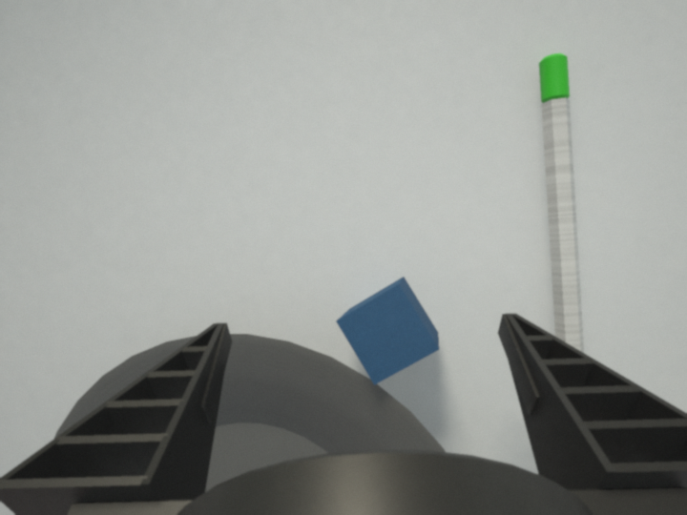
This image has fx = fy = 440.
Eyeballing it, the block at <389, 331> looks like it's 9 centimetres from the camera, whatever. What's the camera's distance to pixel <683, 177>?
13.4 centimetres
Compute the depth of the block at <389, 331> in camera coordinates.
13.2 centimetres
